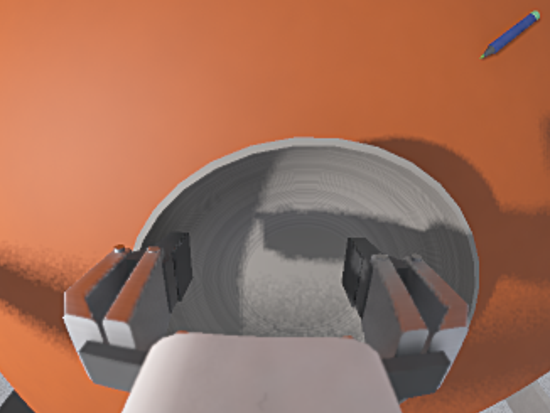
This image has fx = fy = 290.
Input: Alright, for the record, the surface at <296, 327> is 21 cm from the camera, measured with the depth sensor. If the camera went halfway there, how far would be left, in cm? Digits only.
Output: 10.5
